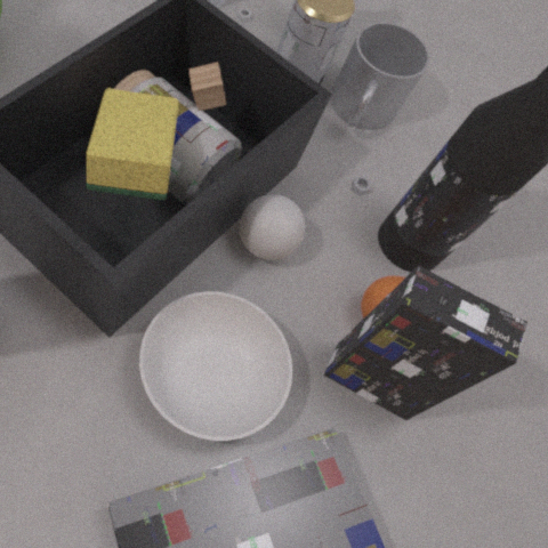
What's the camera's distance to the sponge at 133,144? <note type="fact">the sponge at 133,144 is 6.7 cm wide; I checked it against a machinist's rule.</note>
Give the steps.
True span = 6.7 cm, as given
Edge pixels: (91, 138), (171, 149)
Apparent span = √((171 - 91)² + (149 - 138)²) = 81 px
Focal length ≈ 610 px
Depth = focal length × true span / apparent span = 610 × 6.7 / 81 = 50.5 cm
